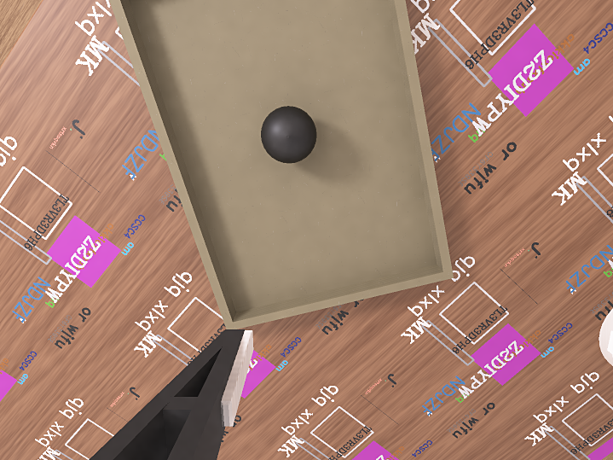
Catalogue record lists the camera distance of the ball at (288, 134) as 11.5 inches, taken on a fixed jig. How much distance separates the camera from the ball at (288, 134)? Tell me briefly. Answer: From what you told me, 11.5 inches.
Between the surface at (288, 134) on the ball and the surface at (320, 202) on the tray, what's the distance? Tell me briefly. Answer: Straight line: 3 inches.
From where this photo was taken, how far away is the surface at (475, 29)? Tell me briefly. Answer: That's 12.4 inches.
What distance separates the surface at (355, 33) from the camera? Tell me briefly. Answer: The depth is 12.3 inches.
